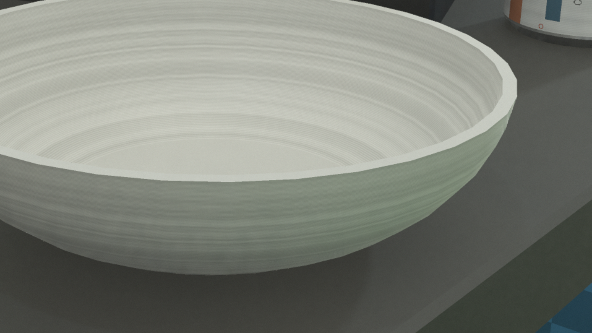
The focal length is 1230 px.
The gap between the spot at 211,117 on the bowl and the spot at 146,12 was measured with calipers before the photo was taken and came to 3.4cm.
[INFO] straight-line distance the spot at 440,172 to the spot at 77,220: 6.8cm.
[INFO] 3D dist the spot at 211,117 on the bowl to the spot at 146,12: 3.4cm.
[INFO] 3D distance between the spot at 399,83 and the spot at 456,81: 2cm.
